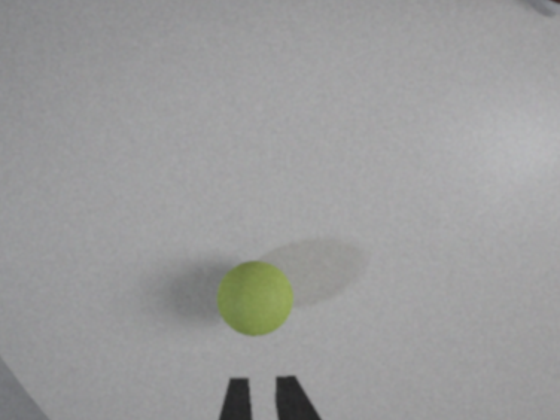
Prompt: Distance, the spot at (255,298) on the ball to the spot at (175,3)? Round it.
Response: Straight line: 24 centimeters.

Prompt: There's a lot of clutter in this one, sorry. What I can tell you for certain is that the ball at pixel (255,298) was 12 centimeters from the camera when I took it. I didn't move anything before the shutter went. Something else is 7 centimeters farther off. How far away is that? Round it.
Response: Going by the figure you gave, it's 19 centimeters.

